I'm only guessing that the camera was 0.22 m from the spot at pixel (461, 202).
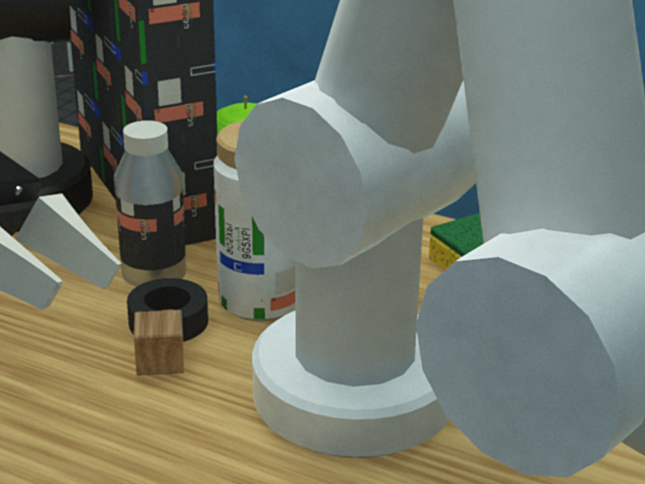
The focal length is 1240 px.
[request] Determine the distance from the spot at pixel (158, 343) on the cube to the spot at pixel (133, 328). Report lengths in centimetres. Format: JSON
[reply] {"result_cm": 5.6}
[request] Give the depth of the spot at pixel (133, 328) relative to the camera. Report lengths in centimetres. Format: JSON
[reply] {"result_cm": 82.9}
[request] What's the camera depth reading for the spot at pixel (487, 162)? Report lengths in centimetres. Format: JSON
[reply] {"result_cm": 51.6}
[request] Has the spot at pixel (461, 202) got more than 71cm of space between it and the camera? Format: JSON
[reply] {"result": true}
